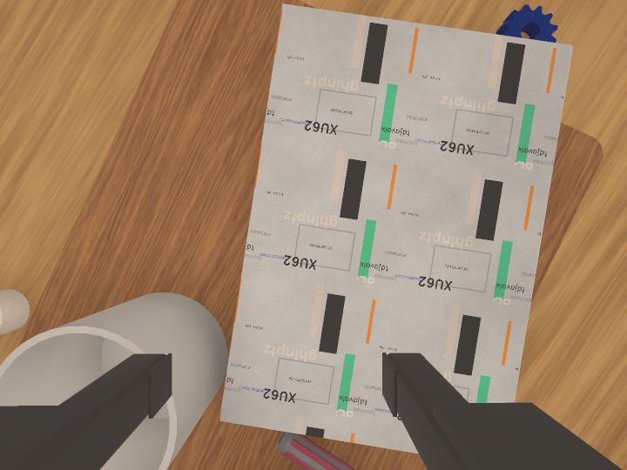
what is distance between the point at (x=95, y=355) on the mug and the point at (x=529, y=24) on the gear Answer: 33 centimetres.
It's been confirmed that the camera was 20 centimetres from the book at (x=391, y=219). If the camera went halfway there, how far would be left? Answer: 10 centimetres.
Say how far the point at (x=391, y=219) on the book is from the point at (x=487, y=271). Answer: 6 centimetres.
